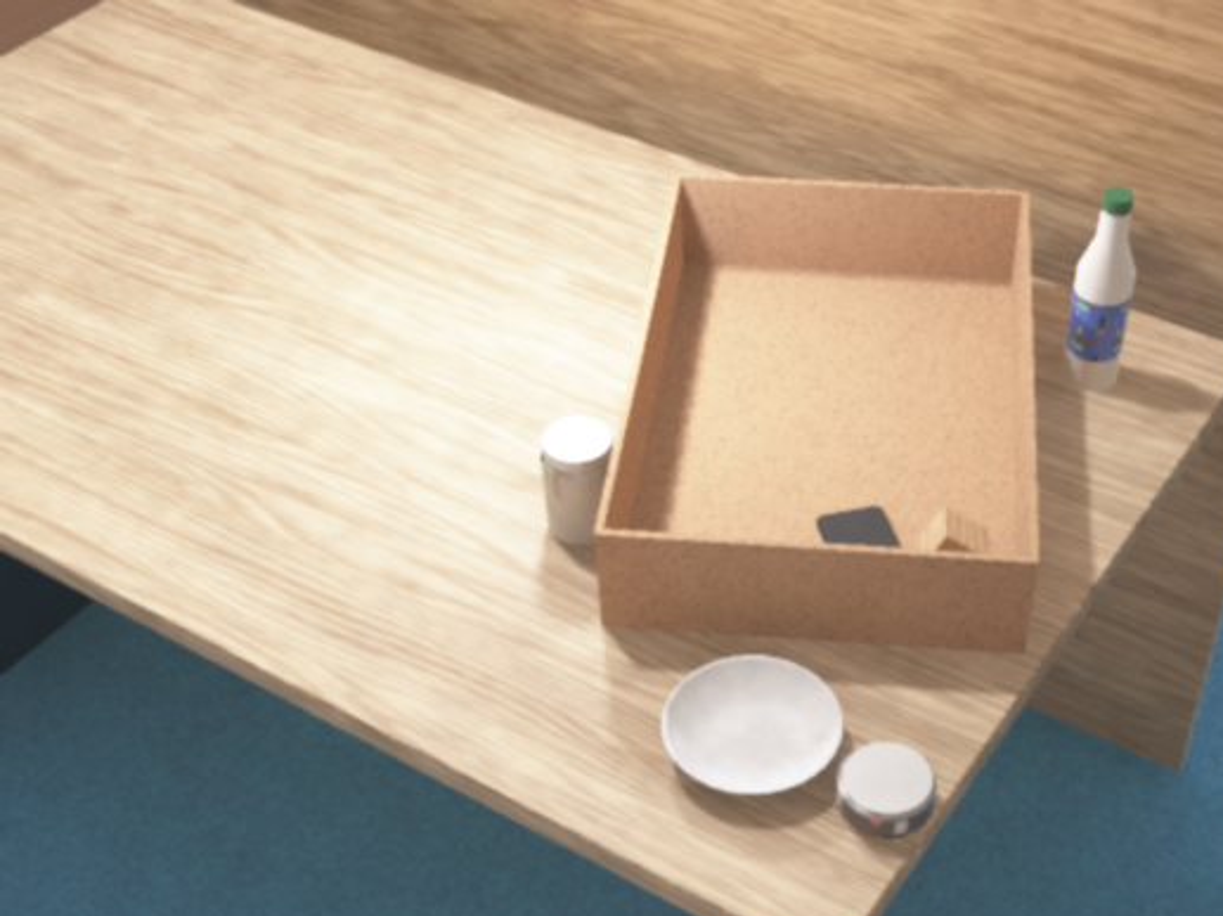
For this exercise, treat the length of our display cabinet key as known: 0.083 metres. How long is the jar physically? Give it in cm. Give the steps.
Depth ≈ 177.5 cm
Opposite edges: (563, 539), (581, 417)
Apparent size = √((581 - 563)² + (539 - 417)²) = 123 px
Focal length ≈ 1820 px
Actual size = depth × apparent size / focal length = 177.5 × 123 / 1820 = 12.0 cm
